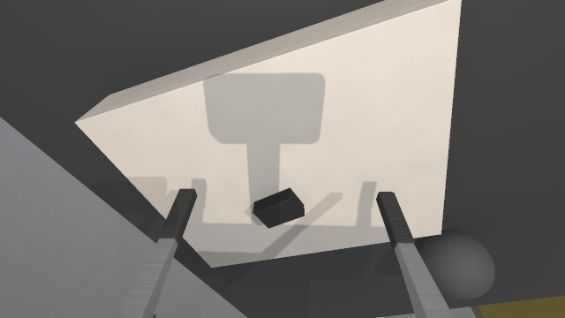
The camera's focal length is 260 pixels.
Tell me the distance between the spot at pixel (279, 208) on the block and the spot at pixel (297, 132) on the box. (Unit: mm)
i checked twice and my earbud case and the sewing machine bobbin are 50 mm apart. About 57 mm.
